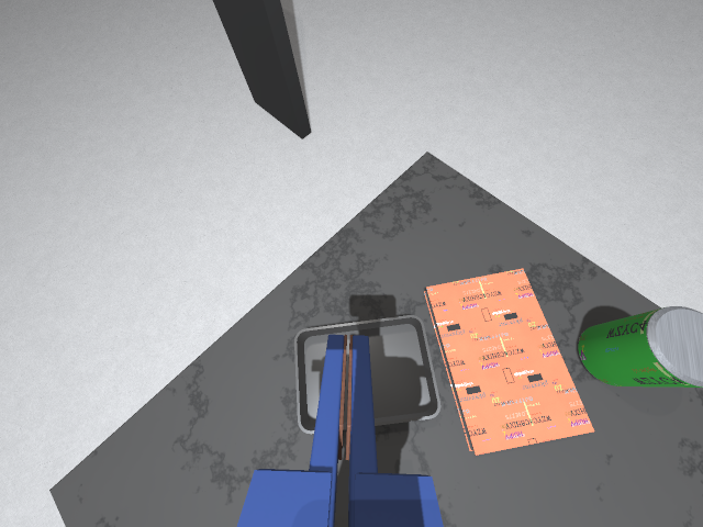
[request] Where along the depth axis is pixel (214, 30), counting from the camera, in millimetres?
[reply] 1999
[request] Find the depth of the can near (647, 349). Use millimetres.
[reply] 280
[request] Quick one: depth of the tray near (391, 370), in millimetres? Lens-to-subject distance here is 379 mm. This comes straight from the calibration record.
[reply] 379
